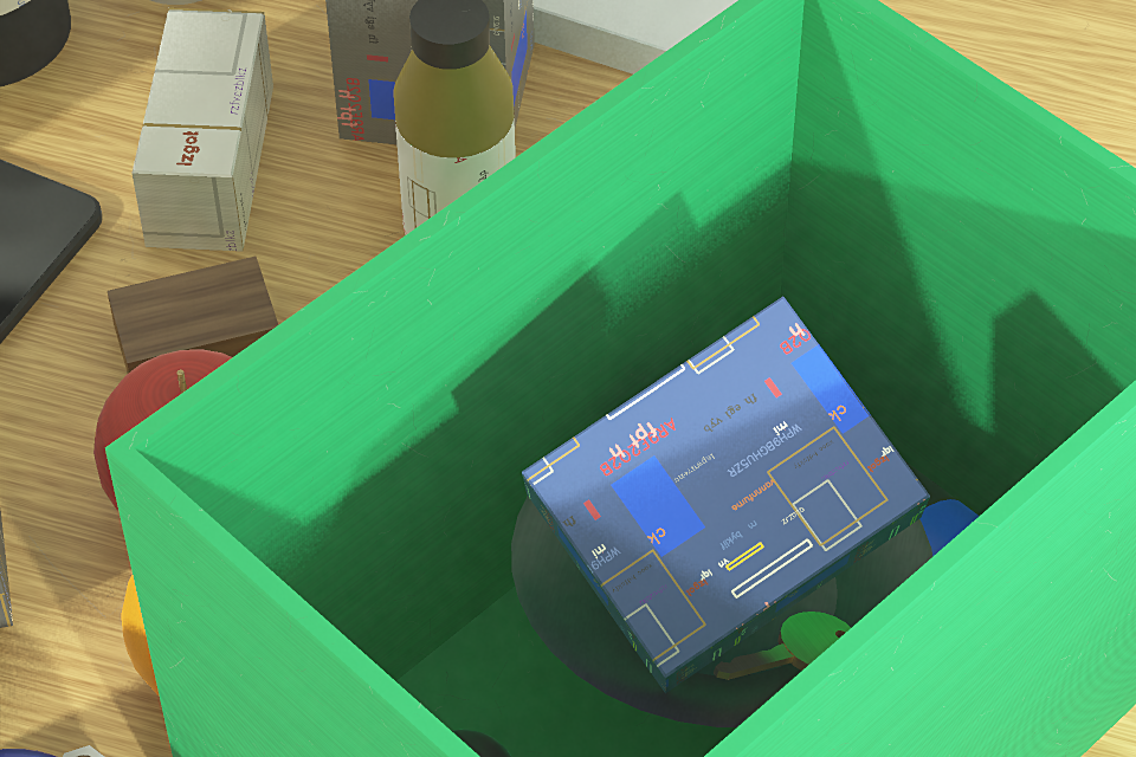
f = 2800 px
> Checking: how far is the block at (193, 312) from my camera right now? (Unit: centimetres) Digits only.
110.7
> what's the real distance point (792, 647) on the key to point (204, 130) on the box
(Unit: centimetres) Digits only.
37.5
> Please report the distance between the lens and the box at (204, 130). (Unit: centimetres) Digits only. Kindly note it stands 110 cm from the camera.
110
